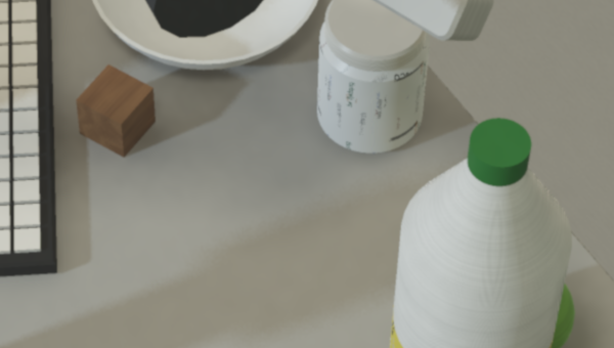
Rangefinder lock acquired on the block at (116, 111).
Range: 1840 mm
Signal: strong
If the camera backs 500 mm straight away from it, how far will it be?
That would be 2340 mm.

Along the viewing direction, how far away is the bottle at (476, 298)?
1415 mm.

